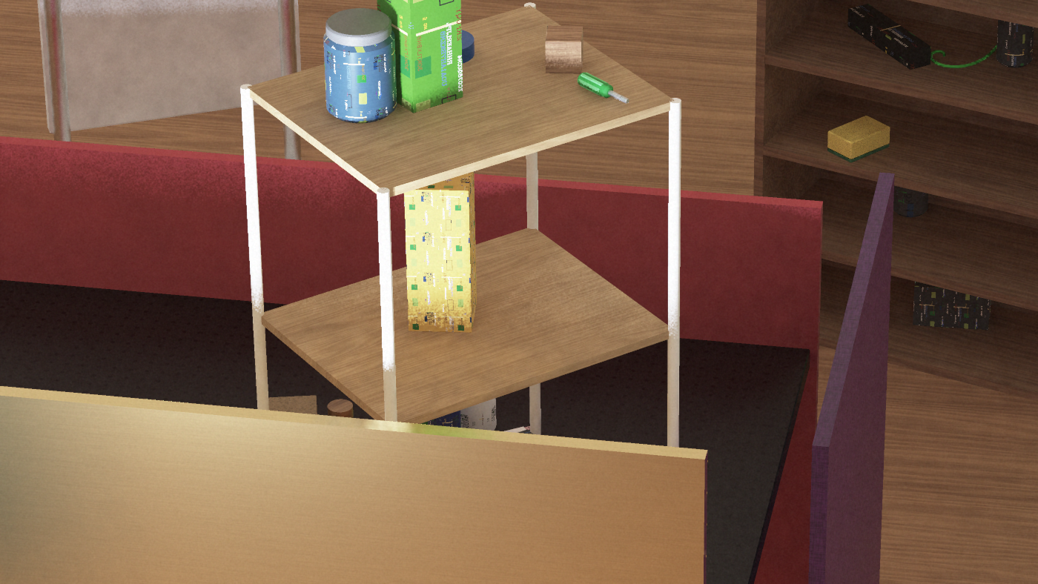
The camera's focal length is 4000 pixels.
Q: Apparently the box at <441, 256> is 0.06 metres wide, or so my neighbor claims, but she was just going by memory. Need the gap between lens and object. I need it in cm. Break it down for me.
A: Real size ≈ 8.4 cm
Edge pixels: (406, 253), (475, 251)
Size in the image = √((475 - 406)² + (253 - 251)²) = 69 px
Depth = focal length × real size / size in the image = 4000 × 8.4 / 69 = 487.0 cm
